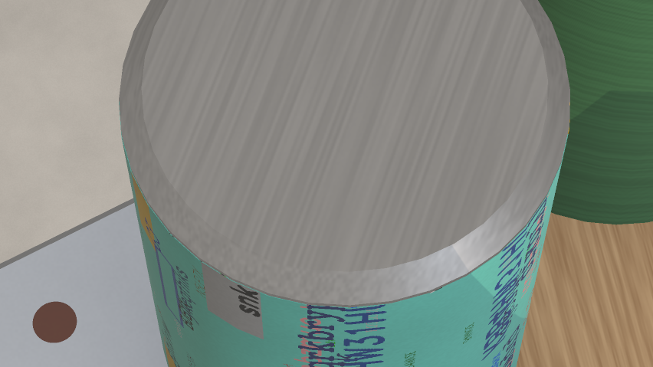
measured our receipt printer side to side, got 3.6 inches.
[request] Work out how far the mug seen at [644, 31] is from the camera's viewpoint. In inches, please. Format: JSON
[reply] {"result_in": 15.4}
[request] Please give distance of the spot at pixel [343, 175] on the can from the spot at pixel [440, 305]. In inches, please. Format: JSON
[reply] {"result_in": 1}
